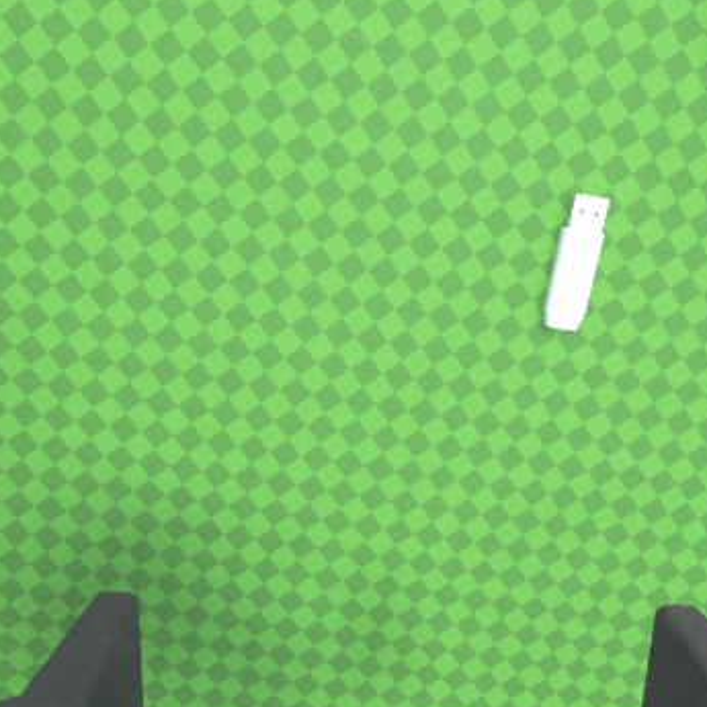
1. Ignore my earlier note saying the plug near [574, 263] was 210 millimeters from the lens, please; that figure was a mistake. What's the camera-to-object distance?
268 millimeters
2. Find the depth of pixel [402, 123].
262 millimeters
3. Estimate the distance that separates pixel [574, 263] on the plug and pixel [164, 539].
188 millimeters
